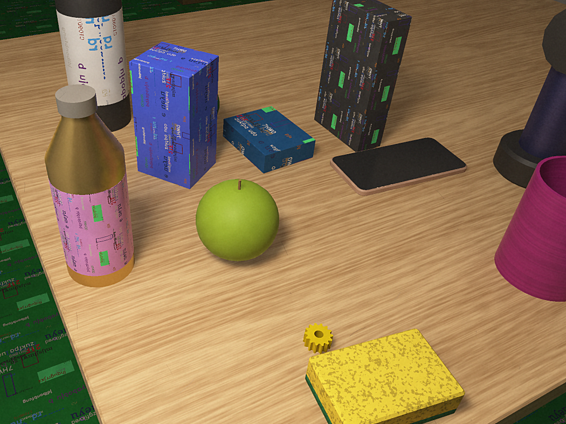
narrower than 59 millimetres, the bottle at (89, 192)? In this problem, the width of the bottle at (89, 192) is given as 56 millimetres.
yes
